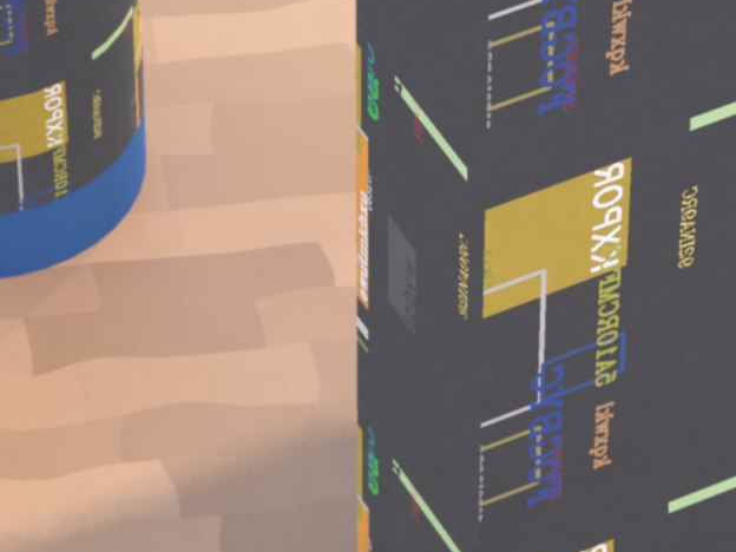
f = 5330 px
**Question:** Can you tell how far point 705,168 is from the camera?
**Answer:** about 29.5 inches

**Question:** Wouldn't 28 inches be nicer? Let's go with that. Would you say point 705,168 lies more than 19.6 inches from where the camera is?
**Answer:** yes

